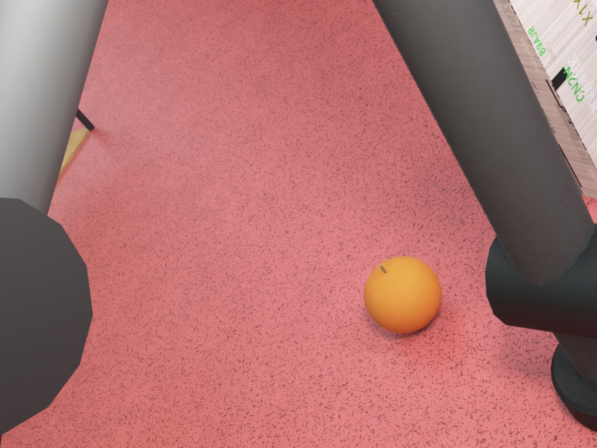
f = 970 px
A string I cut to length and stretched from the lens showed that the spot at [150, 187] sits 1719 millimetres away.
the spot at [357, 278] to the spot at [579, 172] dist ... 311 millimetres
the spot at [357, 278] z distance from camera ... 1237 millimetres
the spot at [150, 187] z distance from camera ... 1719 millimetres
